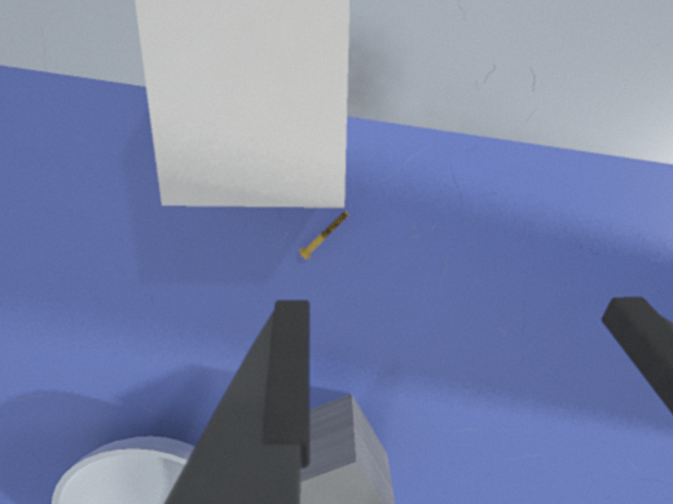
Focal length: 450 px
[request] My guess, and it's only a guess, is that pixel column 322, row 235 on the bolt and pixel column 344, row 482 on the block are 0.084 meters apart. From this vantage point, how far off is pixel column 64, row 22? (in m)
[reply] 0.156 meters.
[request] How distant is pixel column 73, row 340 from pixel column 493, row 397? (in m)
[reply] 0.194 meters.
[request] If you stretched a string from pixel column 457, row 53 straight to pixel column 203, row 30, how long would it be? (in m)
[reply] 0.091 meters.
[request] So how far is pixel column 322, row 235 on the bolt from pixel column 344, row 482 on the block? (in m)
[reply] 0.098 meters.
